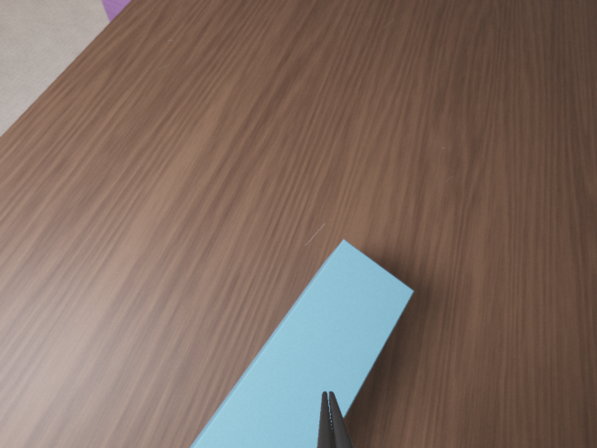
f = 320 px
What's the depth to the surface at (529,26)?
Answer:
46 centimeters
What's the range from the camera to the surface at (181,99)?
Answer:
31 centimeters
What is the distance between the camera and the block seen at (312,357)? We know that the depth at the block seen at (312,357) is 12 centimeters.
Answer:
12 centimeters
